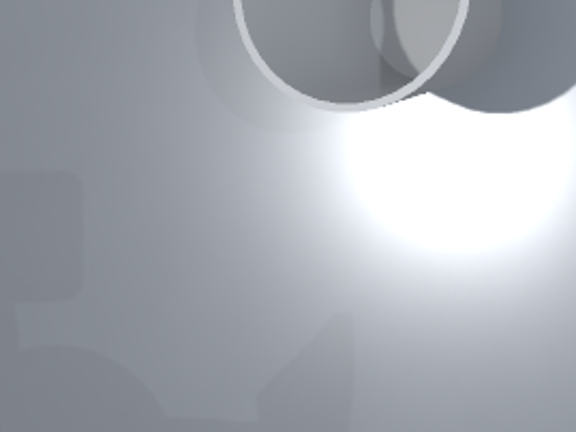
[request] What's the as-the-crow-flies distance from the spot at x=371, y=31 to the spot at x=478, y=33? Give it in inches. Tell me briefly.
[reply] Roughly 3.3 inches.
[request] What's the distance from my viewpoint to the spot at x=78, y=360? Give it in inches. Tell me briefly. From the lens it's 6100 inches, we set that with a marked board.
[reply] Roughly 21.1 inches. The 6100 inches figure must have the wrong number or unit.
